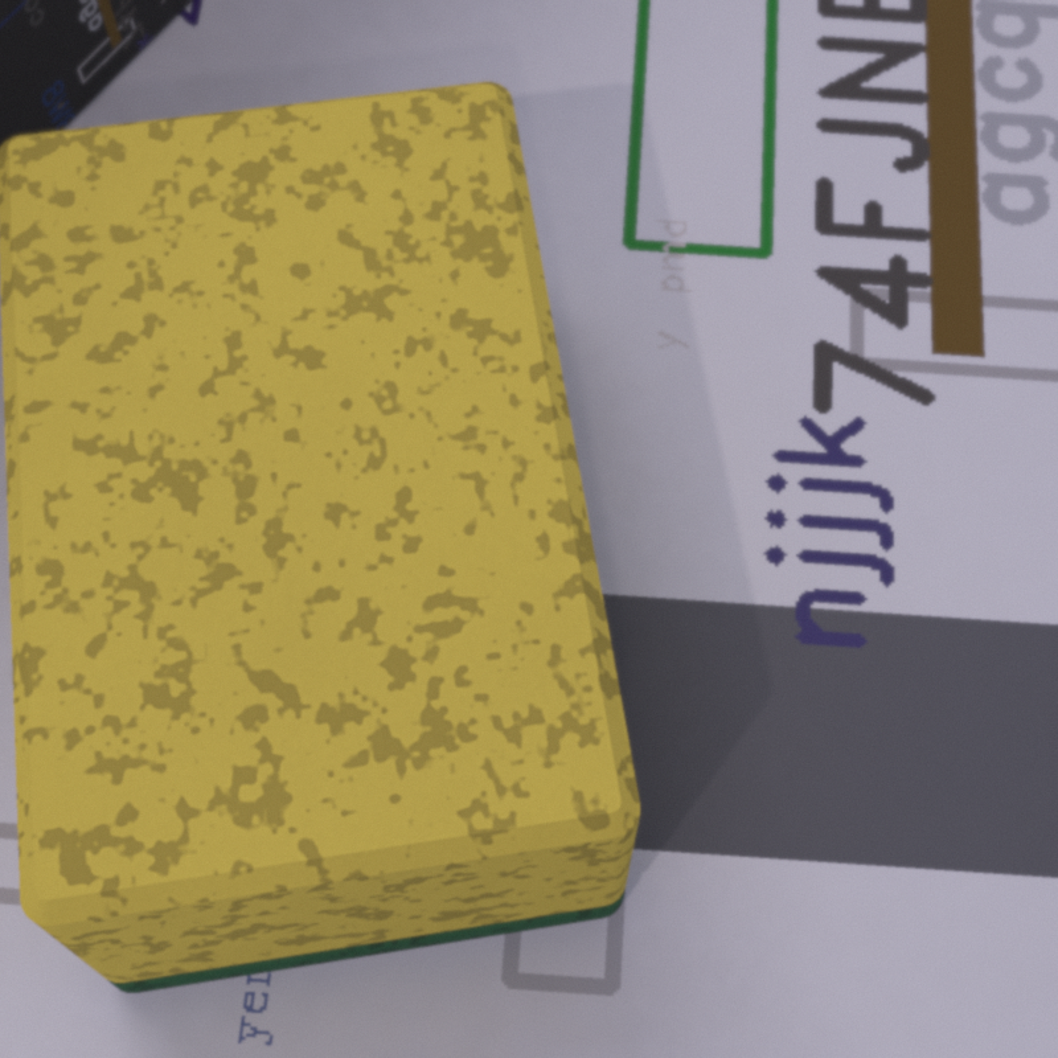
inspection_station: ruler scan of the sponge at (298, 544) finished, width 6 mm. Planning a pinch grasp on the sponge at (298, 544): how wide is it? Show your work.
6 mm can't be right, so I'll go by the picture.
Depth ≈ 18.3 cm
Edges: (10, 572), (585, 505)
Apparent size = sqrt((585 - 10)^2 + (572 - 505)^2) = 579 px
Focal length ≈ 1750 px
Real size = depth * apparent size / focal length = 18.3 * 579 / 1750 = 6.1 cm
